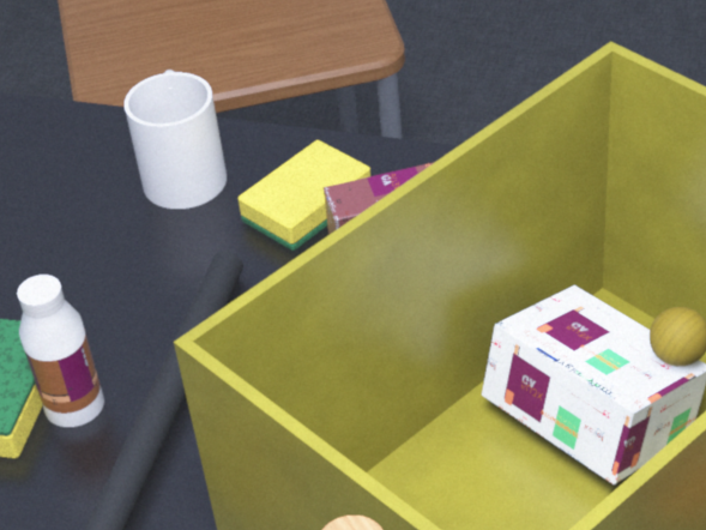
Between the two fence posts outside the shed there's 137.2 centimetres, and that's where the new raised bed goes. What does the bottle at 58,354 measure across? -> around 4.4 centimetres
